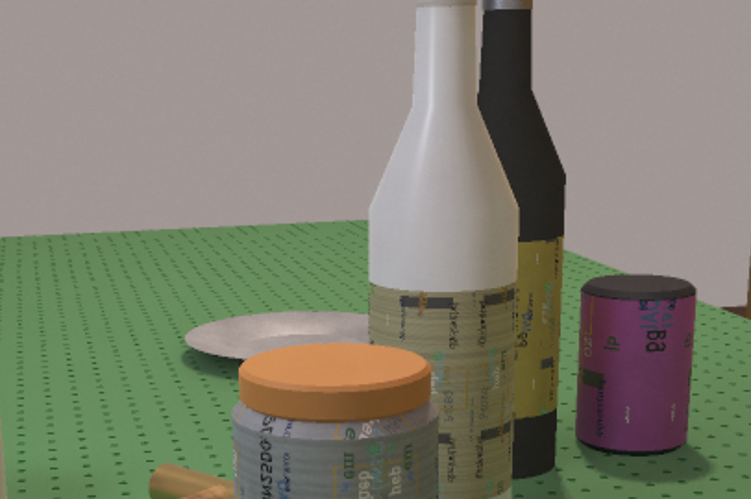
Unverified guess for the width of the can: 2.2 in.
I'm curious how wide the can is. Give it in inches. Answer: Around 2.8 in across.
